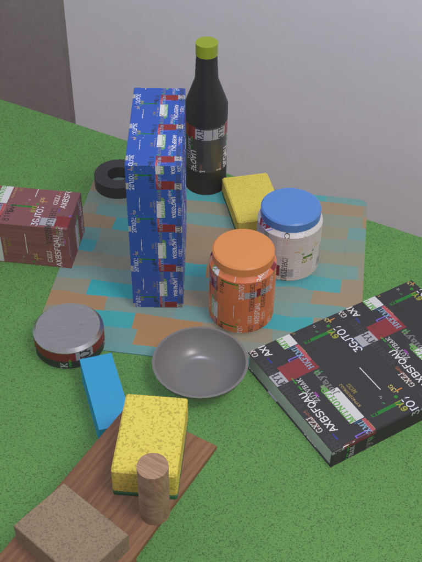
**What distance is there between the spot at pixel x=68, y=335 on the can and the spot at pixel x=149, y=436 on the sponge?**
24.9 cm

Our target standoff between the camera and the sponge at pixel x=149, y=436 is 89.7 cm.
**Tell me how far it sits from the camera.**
96.3 cm

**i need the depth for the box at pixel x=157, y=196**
113.1 cm

